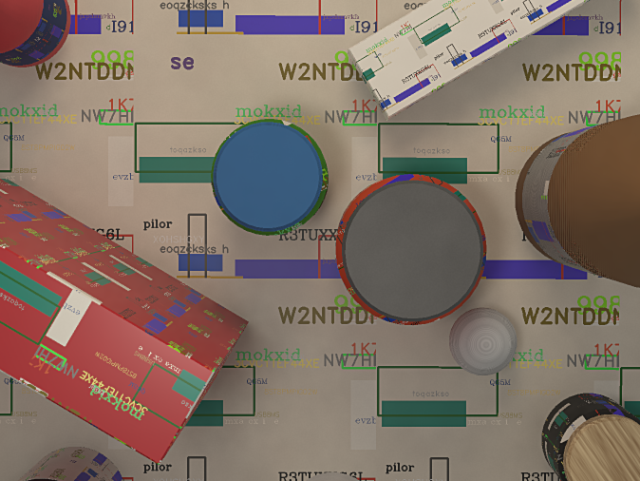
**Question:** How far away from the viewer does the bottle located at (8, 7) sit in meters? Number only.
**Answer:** 0.88

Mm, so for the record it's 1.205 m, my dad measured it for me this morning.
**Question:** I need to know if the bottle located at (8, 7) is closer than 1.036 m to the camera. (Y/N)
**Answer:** N

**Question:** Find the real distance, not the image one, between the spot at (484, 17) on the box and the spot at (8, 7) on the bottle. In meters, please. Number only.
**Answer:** 0.398

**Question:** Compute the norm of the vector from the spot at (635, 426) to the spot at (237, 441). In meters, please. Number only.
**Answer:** 0.355

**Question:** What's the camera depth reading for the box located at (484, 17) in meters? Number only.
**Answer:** 1.327

